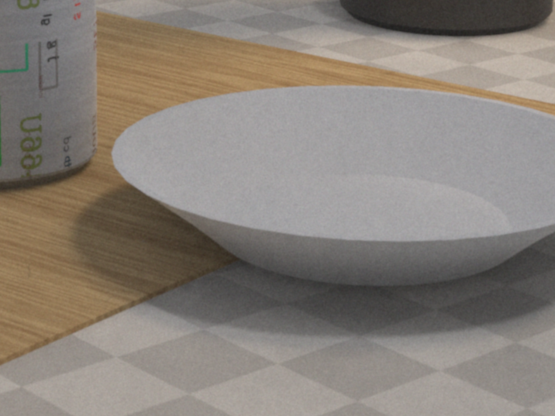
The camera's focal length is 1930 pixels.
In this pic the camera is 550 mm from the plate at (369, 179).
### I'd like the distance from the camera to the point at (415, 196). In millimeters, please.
It's 536 mm away.

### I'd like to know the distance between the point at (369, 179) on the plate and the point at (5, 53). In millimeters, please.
Straight line: 109 mm.

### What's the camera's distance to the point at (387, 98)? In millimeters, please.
It's 571 mm away.

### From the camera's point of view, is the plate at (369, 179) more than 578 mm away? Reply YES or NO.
NO

